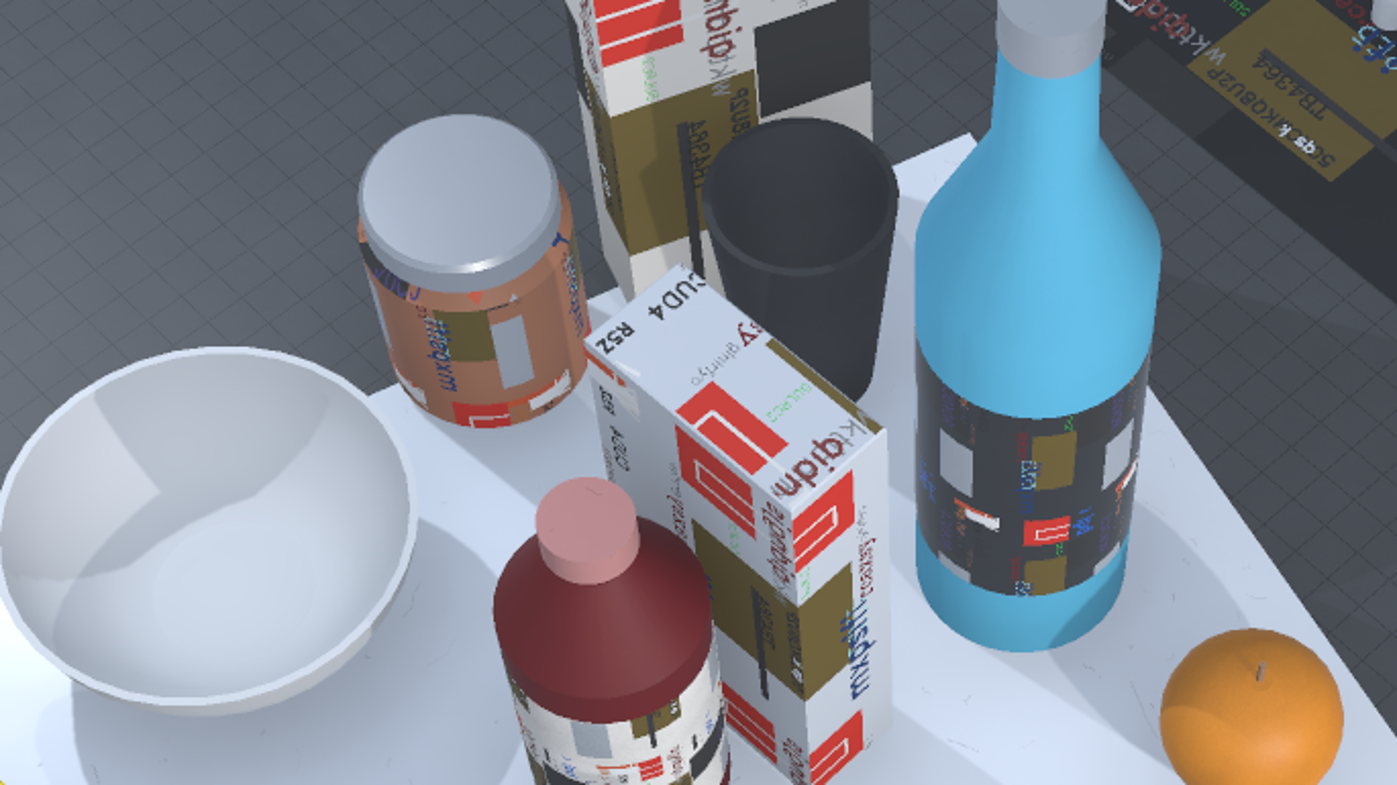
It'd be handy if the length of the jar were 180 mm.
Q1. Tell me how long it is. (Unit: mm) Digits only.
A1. 112

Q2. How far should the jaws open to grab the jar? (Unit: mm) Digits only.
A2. 72

